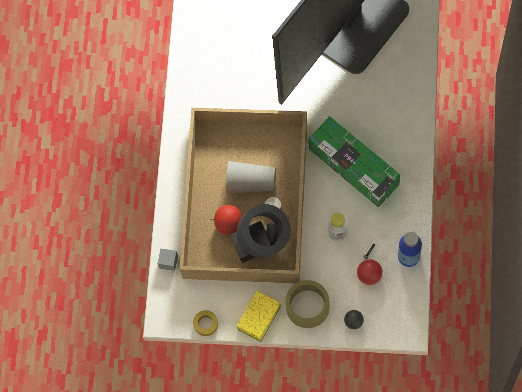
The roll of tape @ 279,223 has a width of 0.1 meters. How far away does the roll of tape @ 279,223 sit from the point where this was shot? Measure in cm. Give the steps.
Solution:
Real size = 10.0 cm (as stated)
Endpoints: (242, 247), (285, 214)
Apparent size = √((285 − 242)² + (247 − 214)²) = 54 px
Focal length ≈ 1650 px
Depth = focal length × real size ÷ apparent size = 1650 × 10.0 ÷ 54 = 305.6 cm
